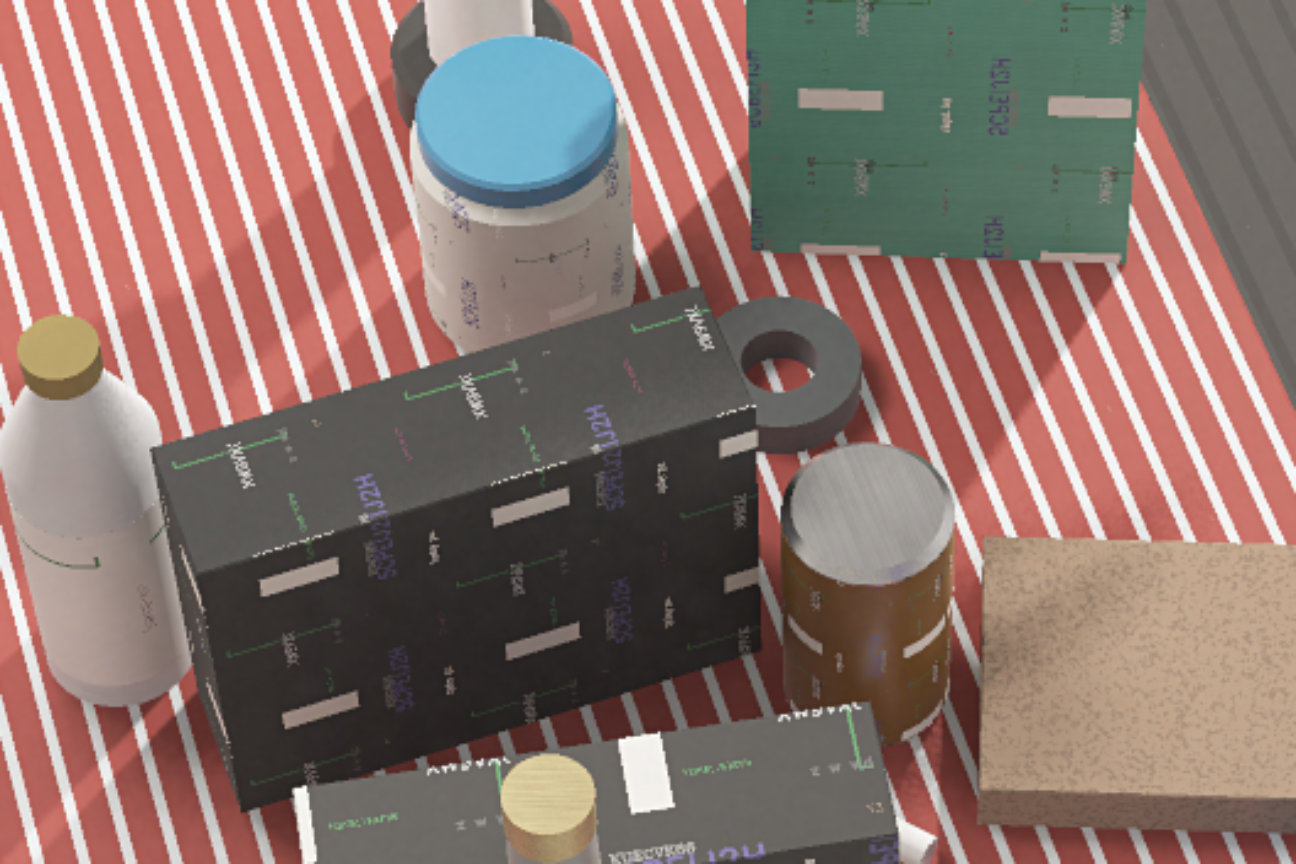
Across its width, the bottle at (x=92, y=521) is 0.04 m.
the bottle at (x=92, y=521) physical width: 0.04 m.
